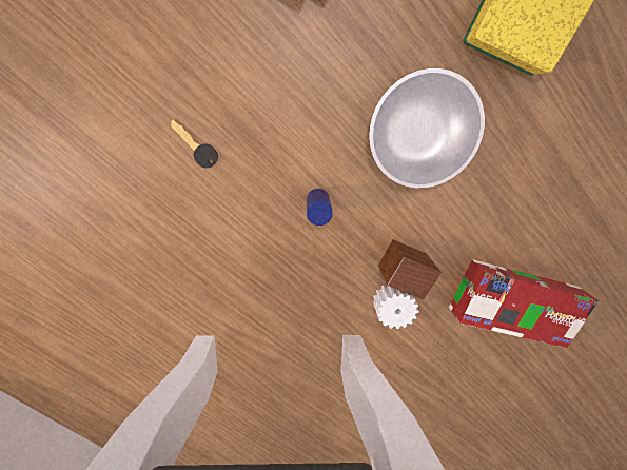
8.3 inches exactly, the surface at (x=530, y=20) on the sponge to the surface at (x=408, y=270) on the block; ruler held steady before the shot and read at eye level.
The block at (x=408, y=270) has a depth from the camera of 11.7 inches.
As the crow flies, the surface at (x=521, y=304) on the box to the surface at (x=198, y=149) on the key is 13.5 inches.
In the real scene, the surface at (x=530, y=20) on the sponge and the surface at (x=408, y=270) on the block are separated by 8.3 inches, point to point.
